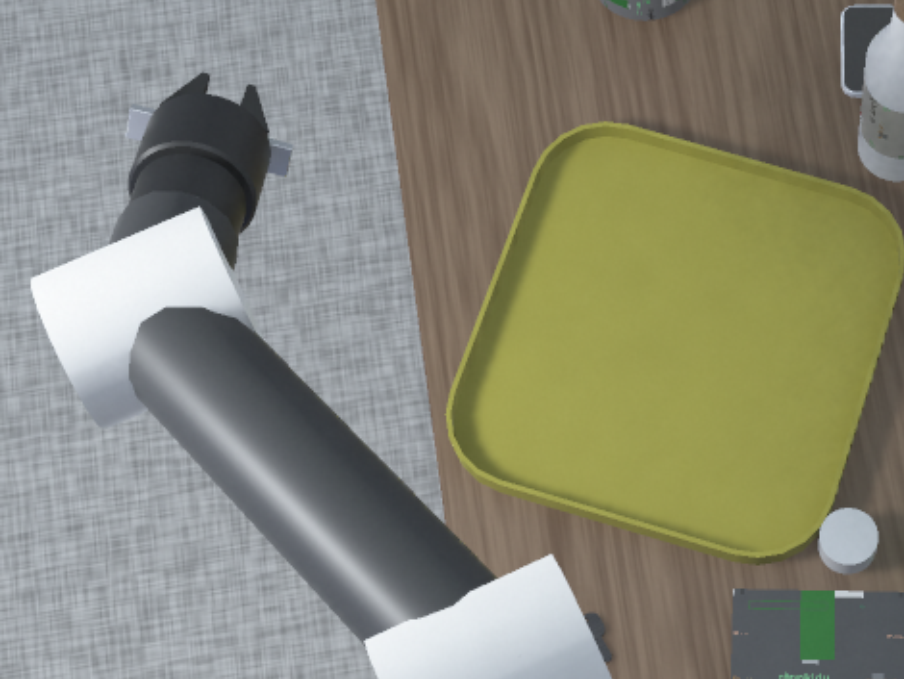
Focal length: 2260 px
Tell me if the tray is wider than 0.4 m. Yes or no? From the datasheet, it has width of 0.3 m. No.
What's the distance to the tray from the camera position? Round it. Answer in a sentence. The camera is 1.7 m from the tray.
